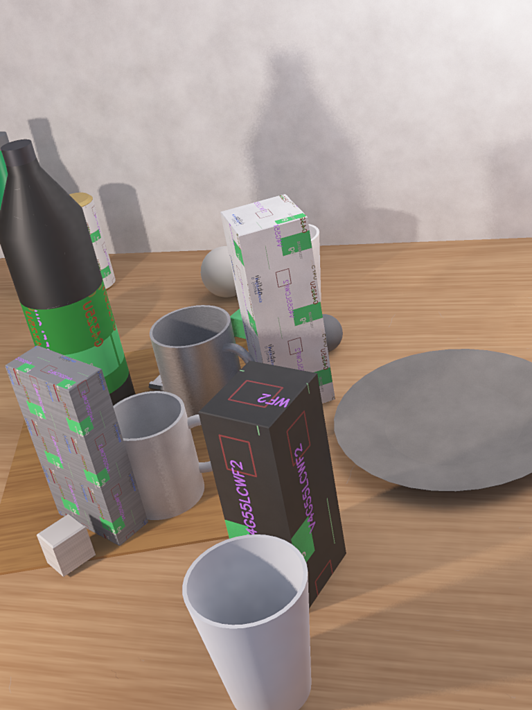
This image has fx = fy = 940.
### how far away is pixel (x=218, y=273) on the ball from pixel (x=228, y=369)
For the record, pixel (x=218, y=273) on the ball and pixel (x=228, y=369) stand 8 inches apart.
8 inches.

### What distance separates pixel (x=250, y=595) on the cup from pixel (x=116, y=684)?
4.3 inches.

